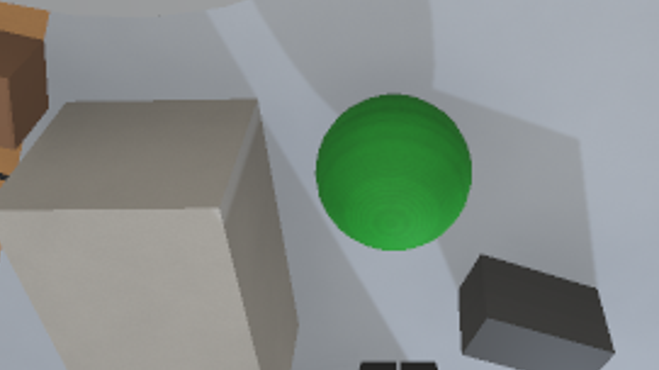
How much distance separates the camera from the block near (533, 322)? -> About 21.3 centimetres.
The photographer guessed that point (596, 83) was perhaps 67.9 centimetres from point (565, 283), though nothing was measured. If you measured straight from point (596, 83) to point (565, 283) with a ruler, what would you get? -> Approximately 7.8 centimetres.
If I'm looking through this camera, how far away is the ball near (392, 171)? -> The camera is 16.6 centimetres from the ball near (392, 171).
